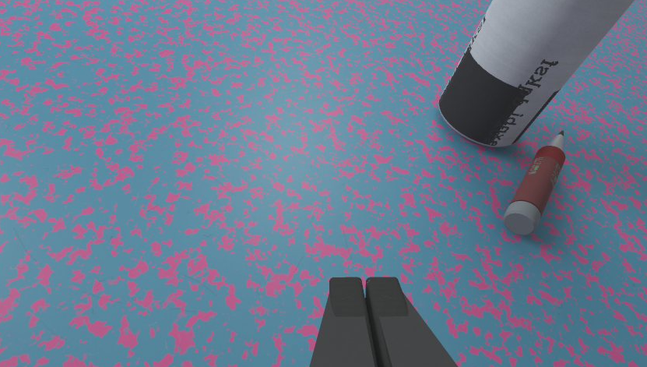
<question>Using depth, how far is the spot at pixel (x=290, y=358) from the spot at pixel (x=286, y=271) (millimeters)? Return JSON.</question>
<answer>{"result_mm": 32}</answer>
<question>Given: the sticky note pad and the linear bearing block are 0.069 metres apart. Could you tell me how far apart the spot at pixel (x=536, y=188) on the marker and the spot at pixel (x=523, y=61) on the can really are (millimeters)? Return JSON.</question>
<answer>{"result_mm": 61}</answer>
